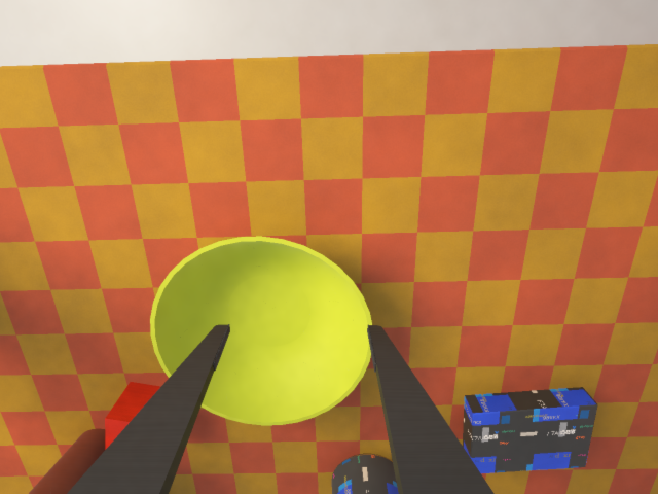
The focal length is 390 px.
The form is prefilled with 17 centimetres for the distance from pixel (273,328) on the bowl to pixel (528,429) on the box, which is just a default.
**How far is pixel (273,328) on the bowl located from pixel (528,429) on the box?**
approx. 22.4 centimetres

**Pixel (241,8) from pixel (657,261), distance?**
approx. 84.4 centimetres

